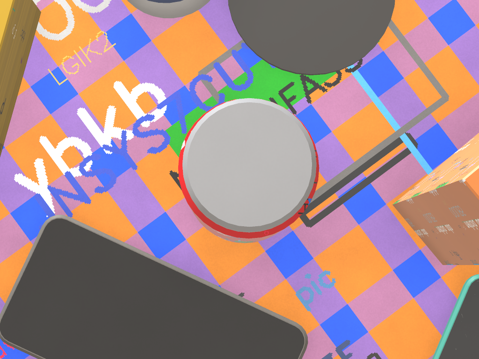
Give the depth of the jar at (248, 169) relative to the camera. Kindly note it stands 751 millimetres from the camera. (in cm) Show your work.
Depth ≈ 75.1 cm (your figure)
No estimate is needed, so the answer is 75.1 cm.
